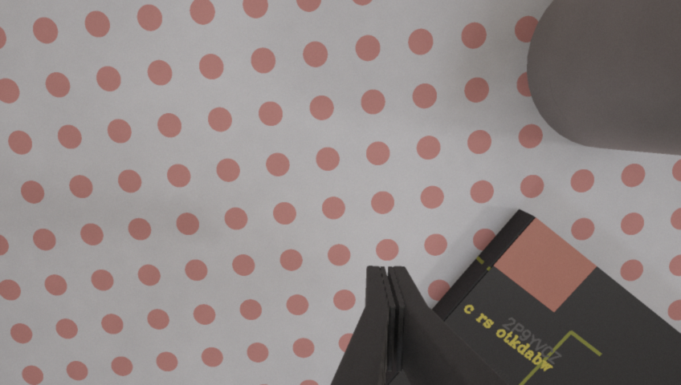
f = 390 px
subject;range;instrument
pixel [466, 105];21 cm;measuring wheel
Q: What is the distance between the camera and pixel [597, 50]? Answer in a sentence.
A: That's 15 cm.
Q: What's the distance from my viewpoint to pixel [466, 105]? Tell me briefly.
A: Depth: 21 cm.
